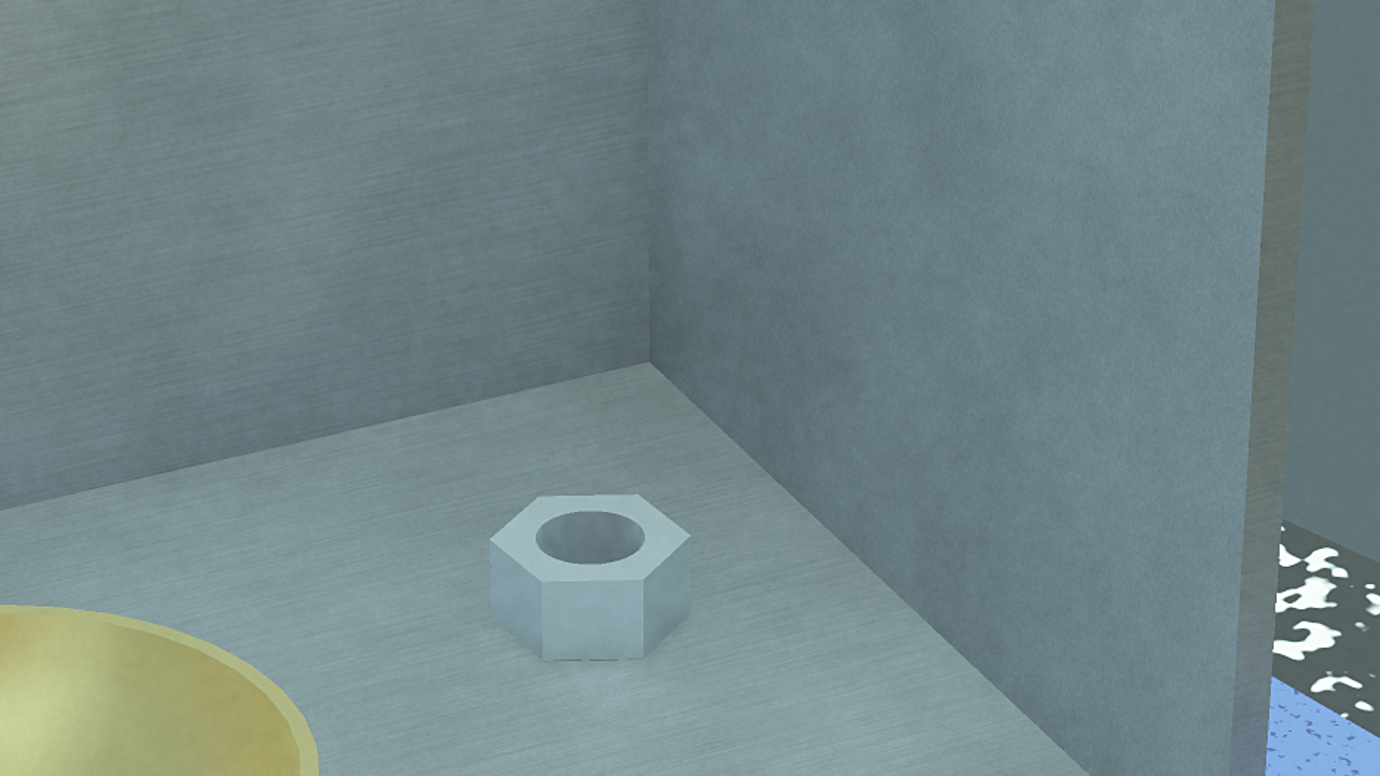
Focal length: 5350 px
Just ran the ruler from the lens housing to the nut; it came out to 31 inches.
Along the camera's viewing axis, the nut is 31 inches out.
